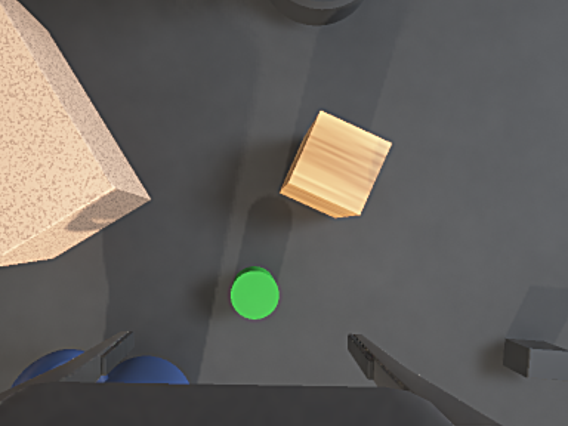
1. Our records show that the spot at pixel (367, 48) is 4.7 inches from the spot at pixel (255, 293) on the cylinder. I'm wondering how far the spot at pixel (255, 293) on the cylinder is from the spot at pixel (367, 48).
4.7 inches
